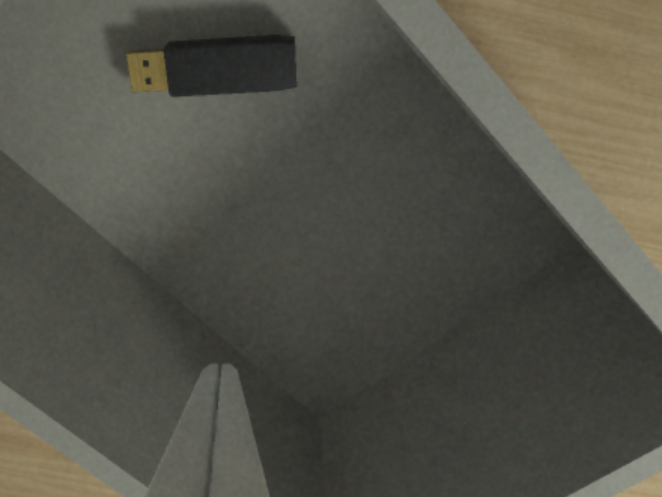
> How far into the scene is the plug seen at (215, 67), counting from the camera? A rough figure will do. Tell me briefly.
Somewhere near 18 centimeters.
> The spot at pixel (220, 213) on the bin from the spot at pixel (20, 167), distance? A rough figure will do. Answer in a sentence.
I get 7 centimeters.
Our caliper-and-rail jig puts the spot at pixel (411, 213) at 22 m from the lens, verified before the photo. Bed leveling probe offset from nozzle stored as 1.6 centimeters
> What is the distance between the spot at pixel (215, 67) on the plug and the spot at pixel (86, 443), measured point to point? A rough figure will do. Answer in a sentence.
It's about 11 centimeters.
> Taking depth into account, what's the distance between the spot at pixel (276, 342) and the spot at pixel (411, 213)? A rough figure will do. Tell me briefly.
Approximately 7 centimeters.
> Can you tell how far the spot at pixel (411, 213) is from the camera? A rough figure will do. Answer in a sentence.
I think there's been a mix-up: it looks like 22 centimeters, not 22 m.
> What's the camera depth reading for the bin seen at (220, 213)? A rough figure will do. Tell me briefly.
Somewhere near 21 centimeters.
